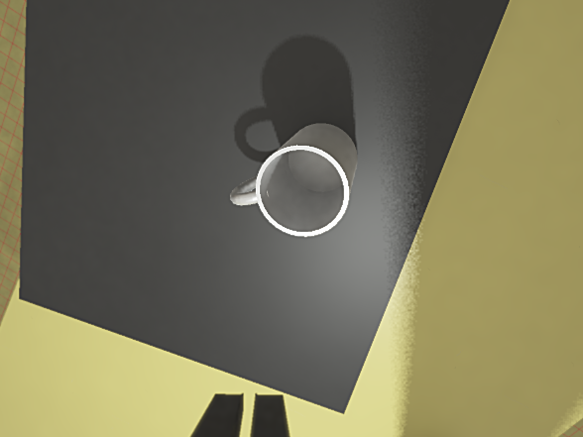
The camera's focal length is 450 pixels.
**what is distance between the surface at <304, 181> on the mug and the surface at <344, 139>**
6.4 cm

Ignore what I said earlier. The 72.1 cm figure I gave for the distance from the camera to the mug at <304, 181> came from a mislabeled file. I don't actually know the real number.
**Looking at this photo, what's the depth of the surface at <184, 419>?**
57.1 cm

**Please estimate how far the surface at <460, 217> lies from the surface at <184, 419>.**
42.1 cm

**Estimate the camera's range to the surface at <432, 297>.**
44.7 cm

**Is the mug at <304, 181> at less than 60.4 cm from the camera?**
yes

